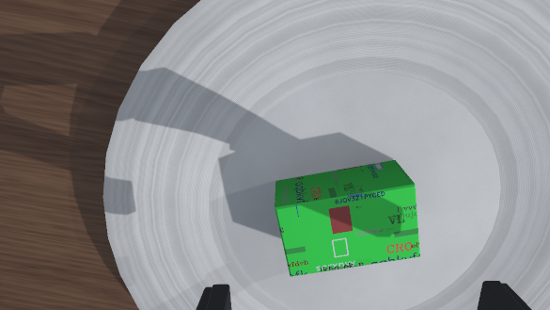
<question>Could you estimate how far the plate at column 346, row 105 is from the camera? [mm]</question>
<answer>179mm</answer>
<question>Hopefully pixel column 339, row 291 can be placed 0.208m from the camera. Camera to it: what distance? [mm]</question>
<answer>219mm</answer>
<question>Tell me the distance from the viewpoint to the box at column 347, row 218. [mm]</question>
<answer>165mm</answer>
